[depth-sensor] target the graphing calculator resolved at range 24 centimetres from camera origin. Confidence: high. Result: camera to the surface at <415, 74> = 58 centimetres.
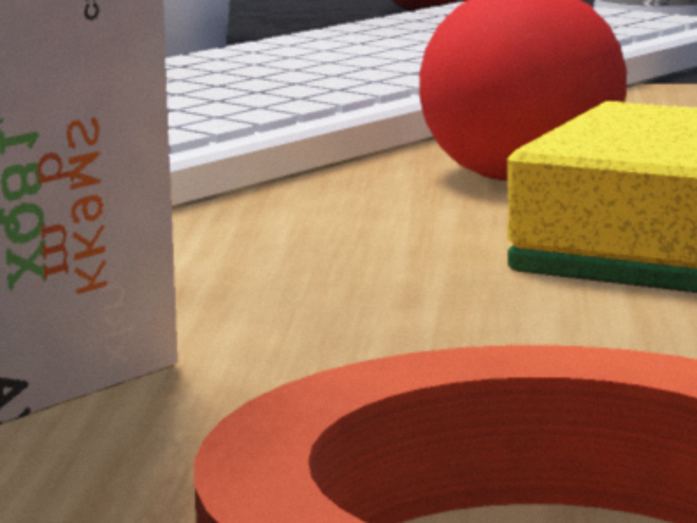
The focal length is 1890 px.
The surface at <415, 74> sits 58 centimetres from the camera.
